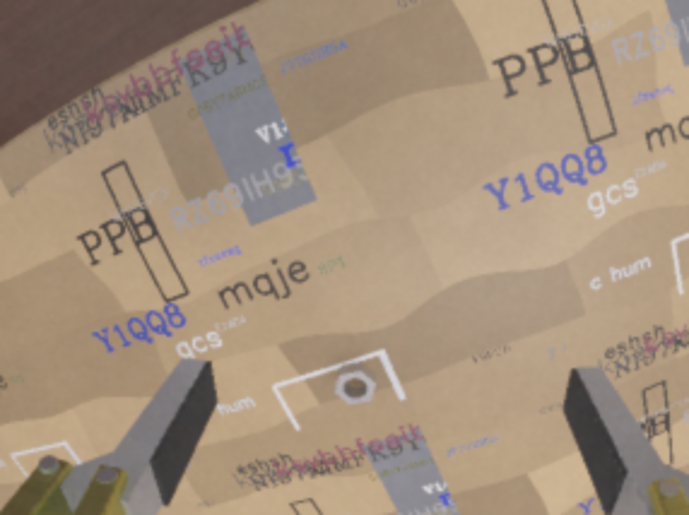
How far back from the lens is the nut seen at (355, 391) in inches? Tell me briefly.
Somewhere near 9.2 inches.

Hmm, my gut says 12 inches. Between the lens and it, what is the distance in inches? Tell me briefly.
It's roughly 9.2 inches from the lens.

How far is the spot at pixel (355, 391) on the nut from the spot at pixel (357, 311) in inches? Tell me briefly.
The distance is about 1.5 inches.

